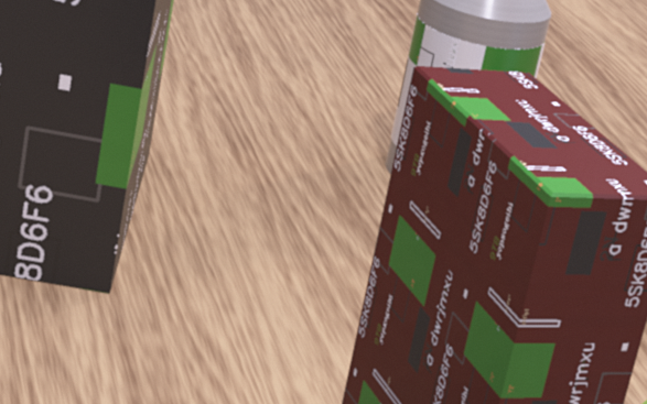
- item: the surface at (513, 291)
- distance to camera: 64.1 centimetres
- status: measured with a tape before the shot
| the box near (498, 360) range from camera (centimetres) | 64.9 |
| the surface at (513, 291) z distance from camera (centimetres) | 64.1 |
